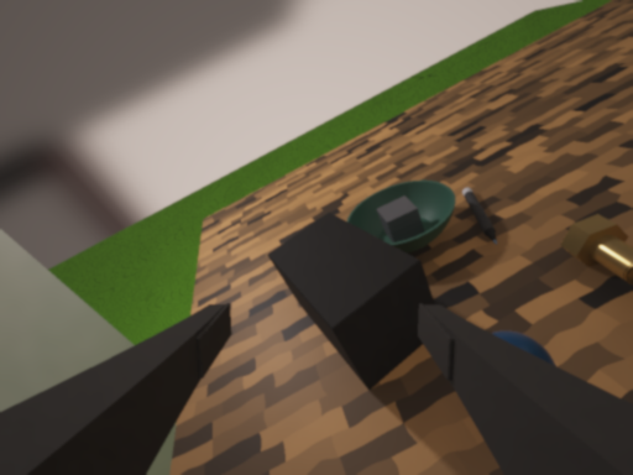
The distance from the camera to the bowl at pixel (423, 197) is 0.363 m.
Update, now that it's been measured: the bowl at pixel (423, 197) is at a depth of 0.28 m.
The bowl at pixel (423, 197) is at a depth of 0.28 m.
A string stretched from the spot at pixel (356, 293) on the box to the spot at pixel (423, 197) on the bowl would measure 0.153 m.
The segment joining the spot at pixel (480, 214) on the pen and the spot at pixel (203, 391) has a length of 0.242 m.
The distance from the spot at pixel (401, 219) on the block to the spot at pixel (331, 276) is 0.096 m.
